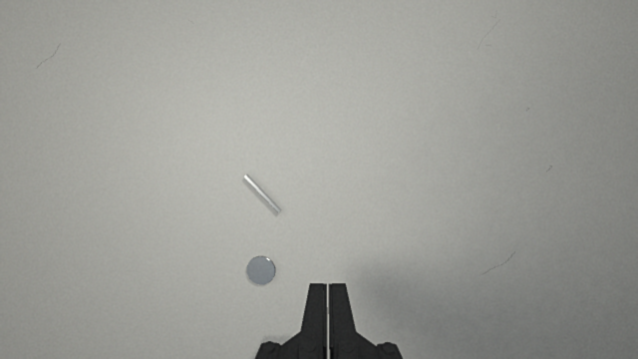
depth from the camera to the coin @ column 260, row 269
0.19 m.
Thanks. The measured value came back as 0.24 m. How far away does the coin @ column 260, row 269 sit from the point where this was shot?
0.24 m.
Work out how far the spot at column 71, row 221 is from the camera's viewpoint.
0.252 m.
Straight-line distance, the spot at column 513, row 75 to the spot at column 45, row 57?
0.402 m.
